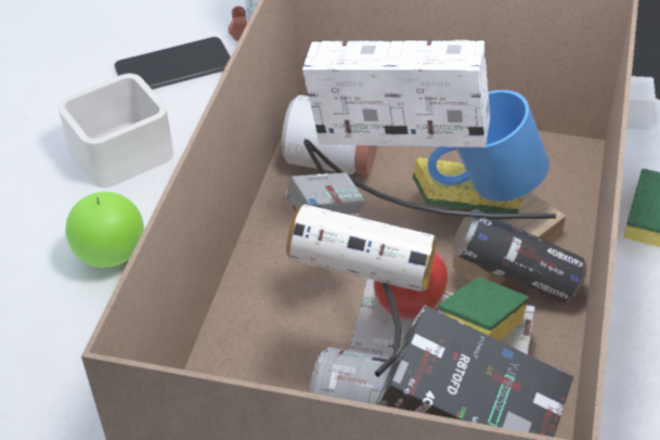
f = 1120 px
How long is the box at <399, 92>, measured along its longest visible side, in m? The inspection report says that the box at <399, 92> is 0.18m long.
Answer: 0.18m.
